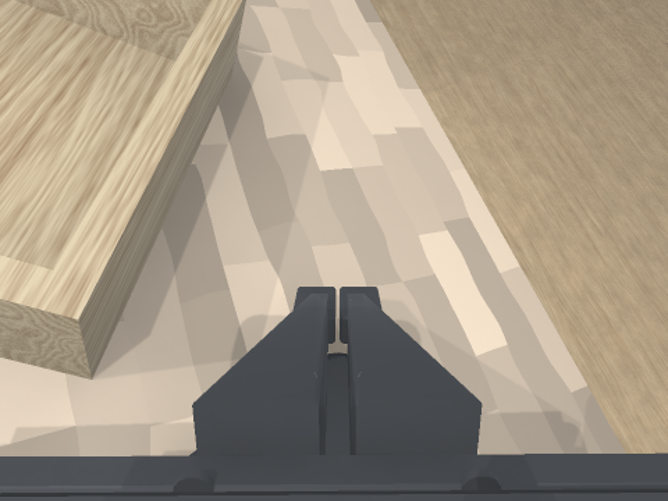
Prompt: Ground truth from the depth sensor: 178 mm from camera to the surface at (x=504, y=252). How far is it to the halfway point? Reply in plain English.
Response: Going by the figure you gave, it's 89 mm.

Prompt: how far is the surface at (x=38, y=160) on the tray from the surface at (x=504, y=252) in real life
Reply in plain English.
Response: The Euclidean distance from the surface at (x=38, y=160) on the tray to the surface at (x=504, y=252) measures 150 mm.

